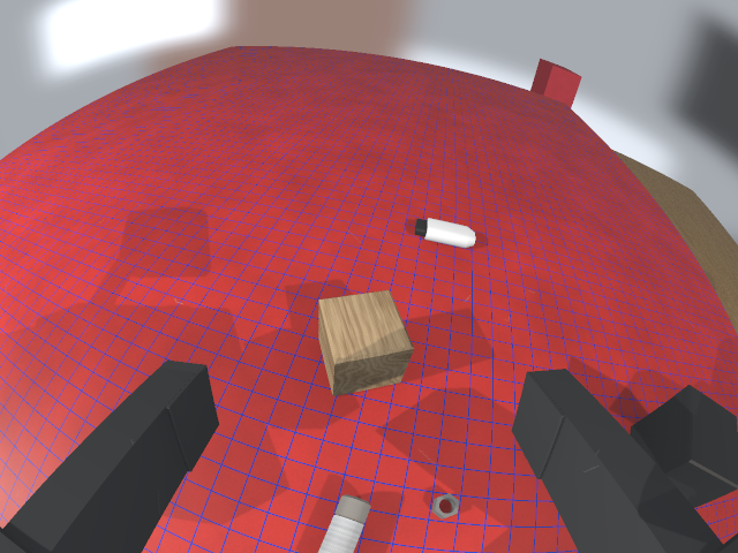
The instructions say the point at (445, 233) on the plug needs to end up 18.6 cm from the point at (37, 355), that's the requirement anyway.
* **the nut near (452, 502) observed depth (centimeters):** 11.7
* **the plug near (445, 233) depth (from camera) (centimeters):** 23
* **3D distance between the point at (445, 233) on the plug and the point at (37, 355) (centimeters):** 27.7
